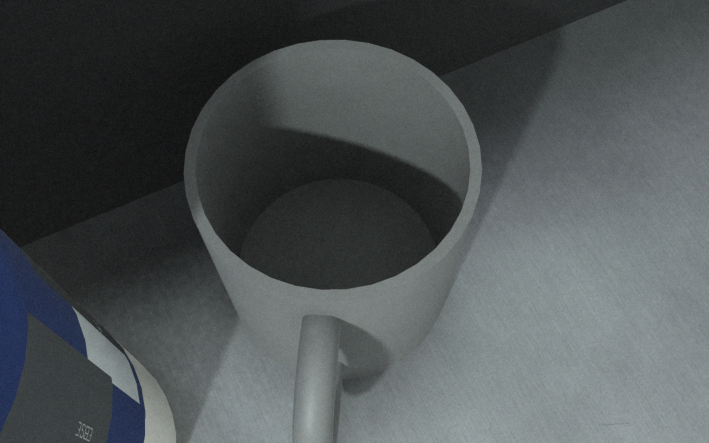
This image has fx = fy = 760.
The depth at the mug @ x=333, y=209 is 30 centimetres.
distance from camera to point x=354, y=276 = 28.8 centimetres
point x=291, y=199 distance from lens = 30.2 centimetres
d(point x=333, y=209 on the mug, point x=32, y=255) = 11.9 centimetres
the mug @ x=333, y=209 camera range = 30 centimetres
